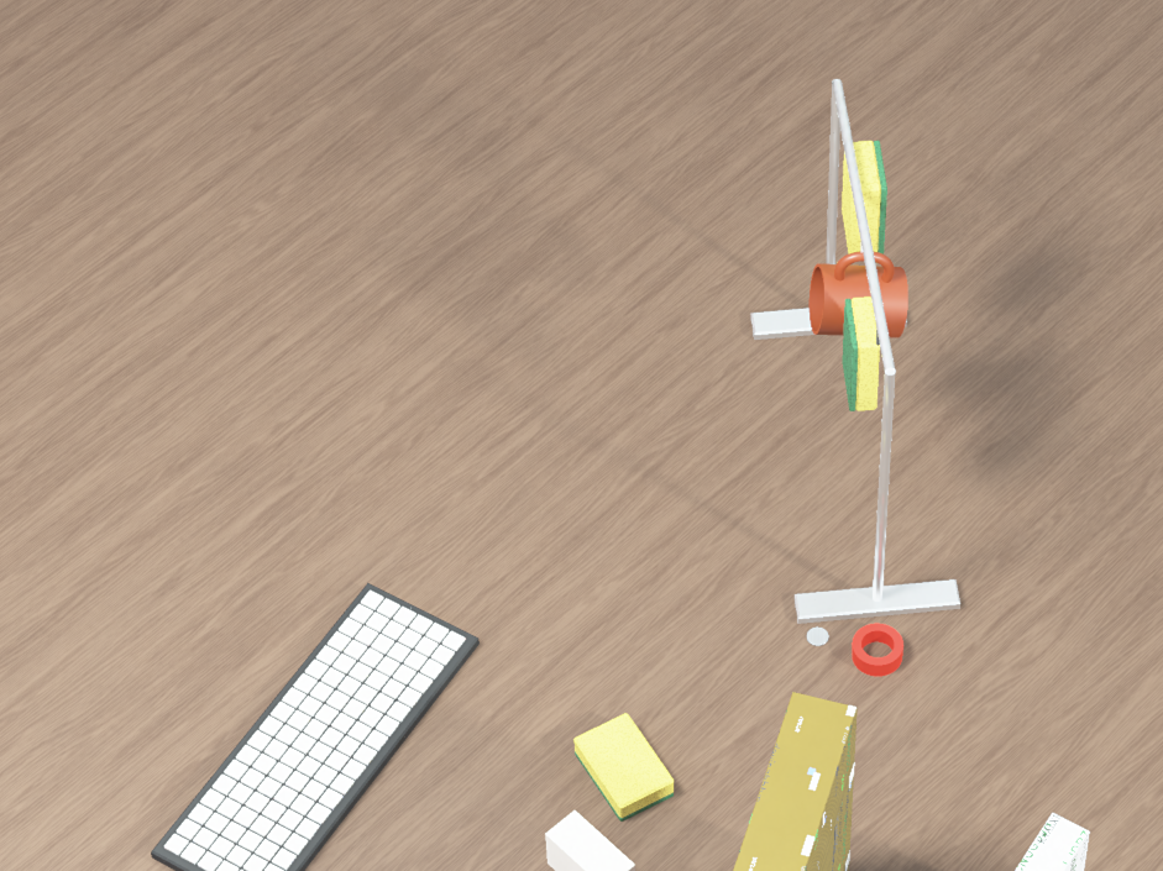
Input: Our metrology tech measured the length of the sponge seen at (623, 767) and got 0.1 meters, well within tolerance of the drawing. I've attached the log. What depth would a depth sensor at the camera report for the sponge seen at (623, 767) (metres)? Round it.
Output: 3.7 meters
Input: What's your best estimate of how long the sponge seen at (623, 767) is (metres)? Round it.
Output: 0.1 meters
